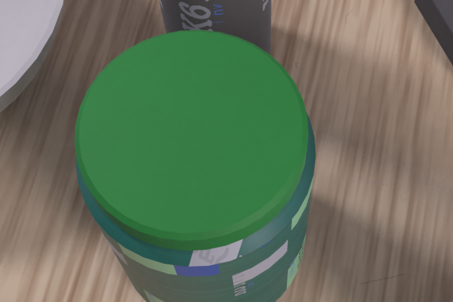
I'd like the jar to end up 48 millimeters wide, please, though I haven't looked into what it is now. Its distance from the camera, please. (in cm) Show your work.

Actual size ~ 8.4 cm
Edge pixels: (103, 233), (307, 114)
Size in the image = sqrt((307 - 103)**2 + (233 - 114)**2) = 236 px
Focal length ~ 810 px
Depth = focal length * actual size / size in the image = 810 * 8.4 / 236 = 28.8 cm
